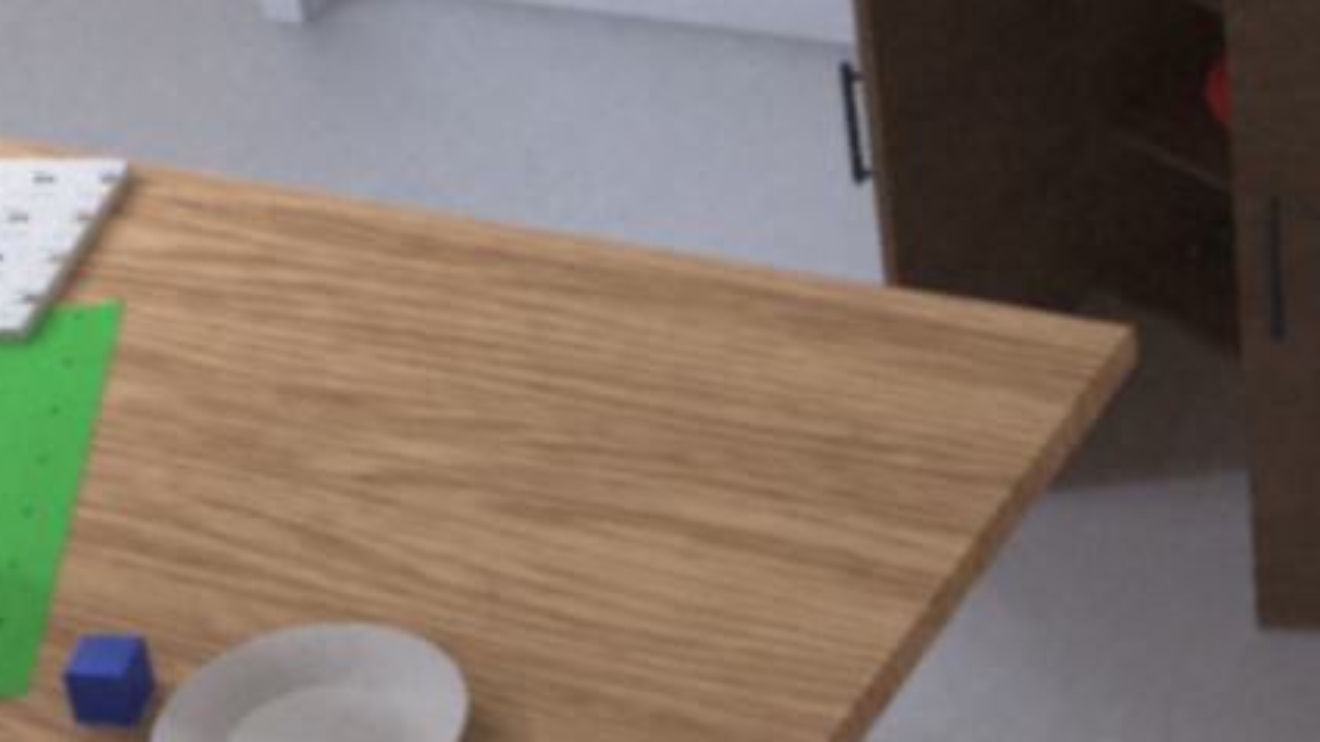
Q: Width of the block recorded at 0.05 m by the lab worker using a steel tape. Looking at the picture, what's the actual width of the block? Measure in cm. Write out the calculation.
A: True span ≈ 5.0 cm, as given
So the width is 5.0 cm.
